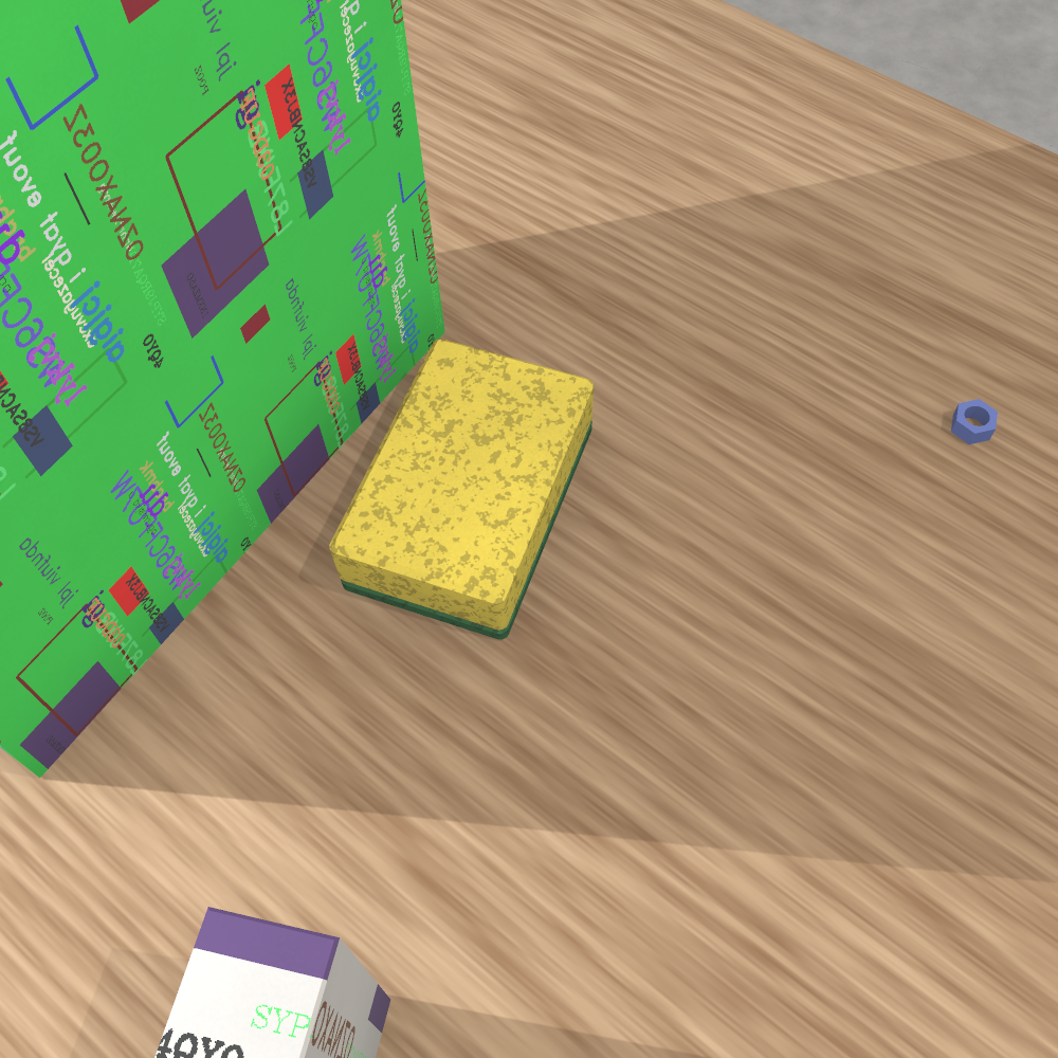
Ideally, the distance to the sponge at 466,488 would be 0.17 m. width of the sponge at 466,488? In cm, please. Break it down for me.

Distance ~ 36.2 cm
Opposite edges: (378, 448), (555, 520)
Size in pixels = sqrt((555 - 378)**2 + (520 - 448)**2) = 191 px
Focal length ~ 1150 px
Actual size = distance * size in pixels / focal length = 36.2 * 191 / 1150 = 6.0 cm
